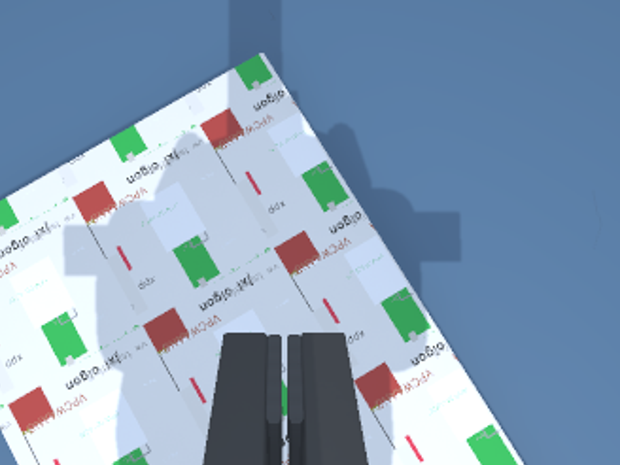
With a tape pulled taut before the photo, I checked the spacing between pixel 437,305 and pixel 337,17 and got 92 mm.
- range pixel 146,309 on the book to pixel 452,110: 107 mm.
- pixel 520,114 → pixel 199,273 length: 106 mm.
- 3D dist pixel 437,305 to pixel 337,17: 92 mm.
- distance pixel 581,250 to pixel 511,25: 71 mm.
